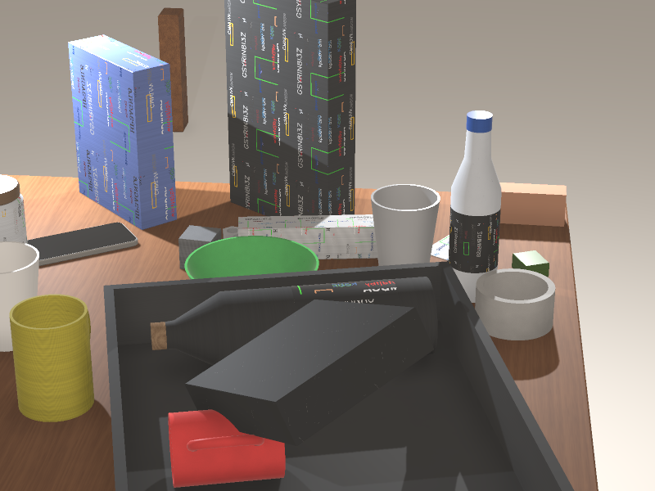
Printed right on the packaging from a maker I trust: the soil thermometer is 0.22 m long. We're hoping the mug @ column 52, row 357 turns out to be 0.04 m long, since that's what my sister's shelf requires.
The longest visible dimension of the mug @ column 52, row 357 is 0.13 m.
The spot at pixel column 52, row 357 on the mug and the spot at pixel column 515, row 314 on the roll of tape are 0.53 m apart.
